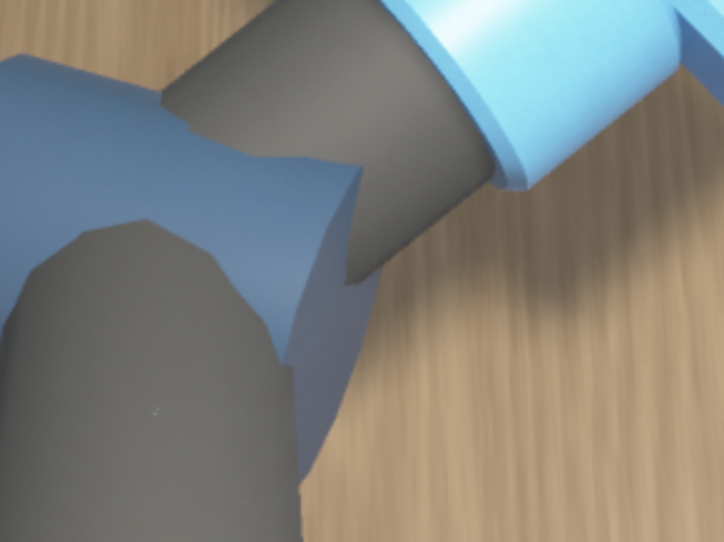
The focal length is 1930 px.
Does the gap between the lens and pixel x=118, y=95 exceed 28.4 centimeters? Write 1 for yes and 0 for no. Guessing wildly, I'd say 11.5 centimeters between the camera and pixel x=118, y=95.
1

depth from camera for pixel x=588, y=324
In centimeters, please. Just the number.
70.3

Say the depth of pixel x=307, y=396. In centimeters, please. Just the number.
39.4

